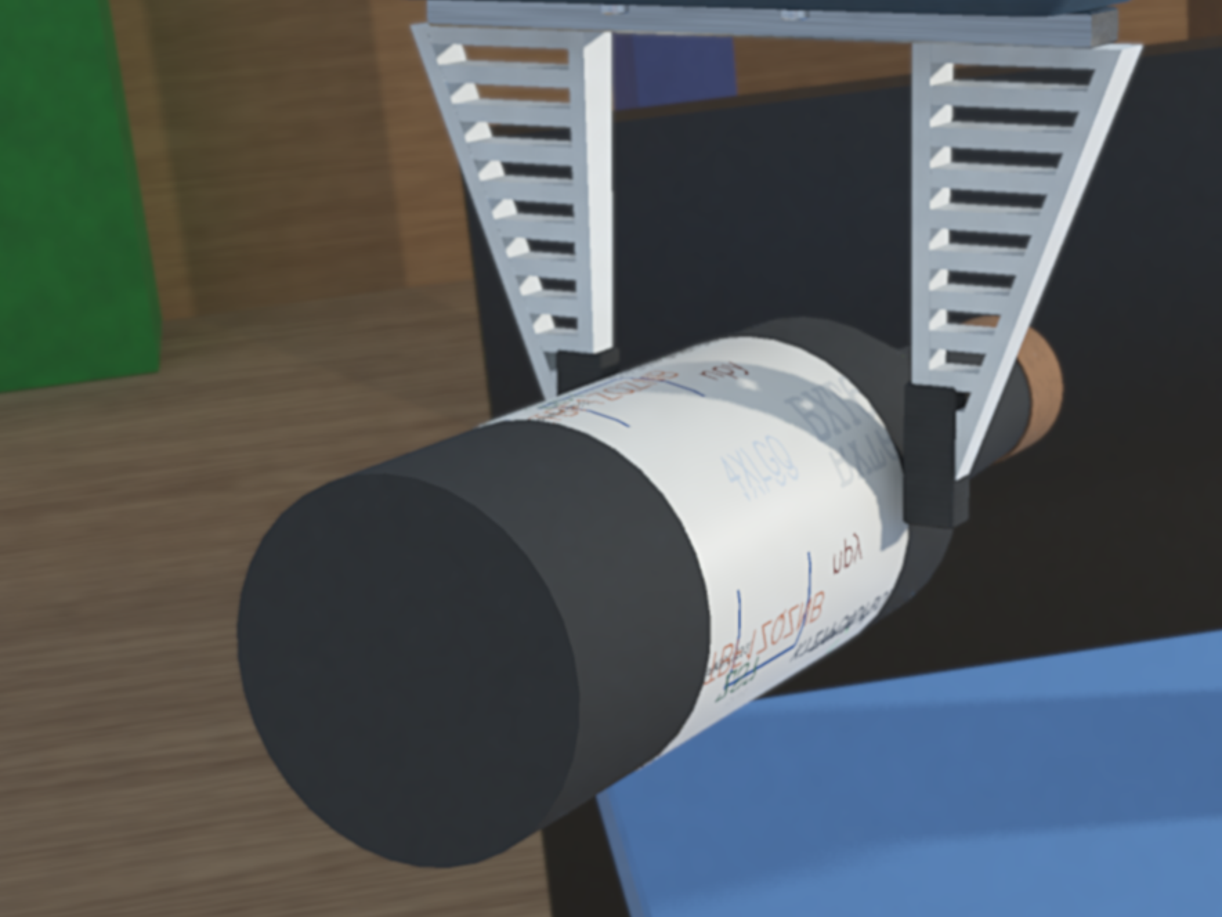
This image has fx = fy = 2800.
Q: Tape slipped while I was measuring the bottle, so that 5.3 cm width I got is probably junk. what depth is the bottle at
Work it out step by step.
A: Real size ≈ 5.8 cm
Edge pixels: (534, 406), (663, 752)
Apparent size = √((663 − 534)² + (752 − 406)²) = 369 px
Distance = focal length × real size ÷ apparent size = 2800 × 5.8 ÷ 369 = 44.0 cm
